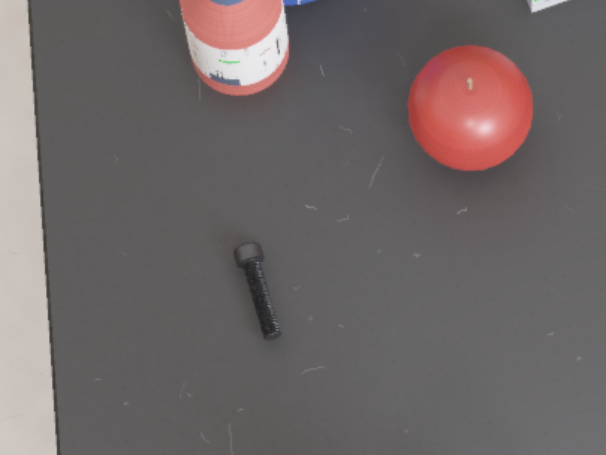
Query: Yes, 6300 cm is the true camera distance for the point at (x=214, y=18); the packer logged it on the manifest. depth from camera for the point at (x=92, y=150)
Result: 205 cm.
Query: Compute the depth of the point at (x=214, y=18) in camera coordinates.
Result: Roughly 197 cm. The 6300 cm figure must have the wrong number or unit.
